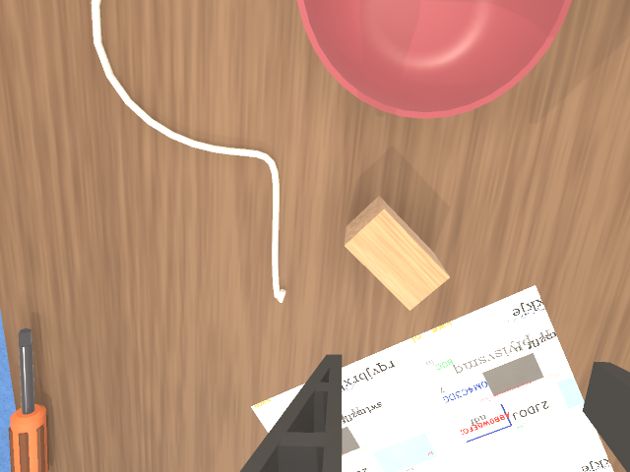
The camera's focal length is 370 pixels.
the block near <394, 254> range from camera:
18.5 cm
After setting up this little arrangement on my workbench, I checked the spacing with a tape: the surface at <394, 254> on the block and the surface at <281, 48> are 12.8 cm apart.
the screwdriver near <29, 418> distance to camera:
27.2 cm
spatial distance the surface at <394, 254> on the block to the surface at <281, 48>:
12.8 cm
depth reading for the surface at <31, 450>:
27.8 cm
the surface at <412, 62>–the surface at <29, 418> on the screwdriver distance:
34.2 cm
